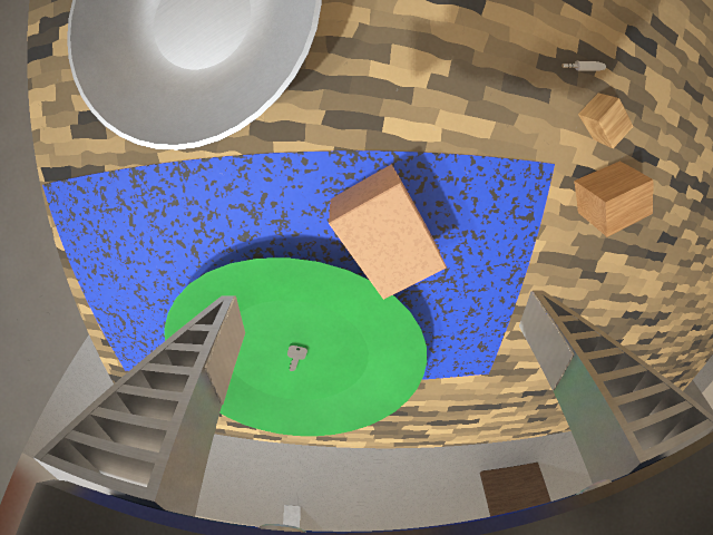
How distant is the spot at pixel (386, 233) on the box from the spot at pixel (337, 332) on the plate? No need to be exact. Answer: Close to 13 cm.
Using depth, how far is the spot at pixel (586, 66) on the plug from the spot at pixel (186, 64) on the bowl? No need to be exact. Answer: Around 28 cm, point to point.
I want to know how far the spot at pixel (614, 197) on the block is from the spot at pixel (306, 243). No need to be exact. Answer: Roughly 24 cm in a straight line.
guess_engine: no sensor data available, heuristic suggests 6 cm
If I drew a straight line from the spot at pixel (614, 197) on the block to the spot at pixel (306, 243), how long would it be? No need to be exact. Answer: Straight line: 24 cm.
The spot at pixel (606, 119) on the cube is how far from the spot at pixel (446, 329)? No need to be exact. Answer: Close to 24 cm.
